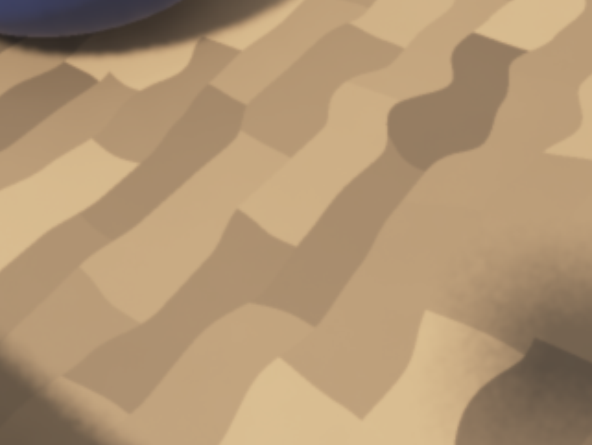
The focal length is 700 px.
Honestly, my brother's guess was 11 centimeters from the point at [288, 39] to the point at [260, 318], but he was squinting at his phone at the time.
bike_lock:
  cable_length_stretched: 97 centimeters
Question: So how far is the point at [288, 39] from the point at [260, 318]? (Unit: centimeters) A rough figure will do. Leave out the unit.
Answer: 10

